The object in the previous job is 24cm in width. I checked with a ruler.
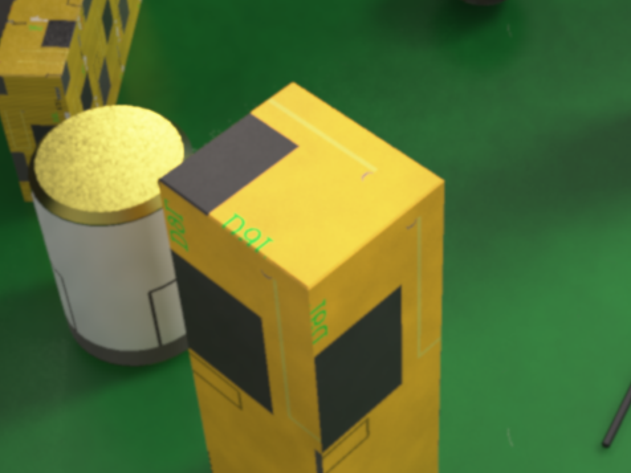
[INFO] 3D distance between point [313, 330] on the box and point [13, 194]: 36cm
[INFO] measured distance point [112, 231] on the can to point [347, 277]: 19cm
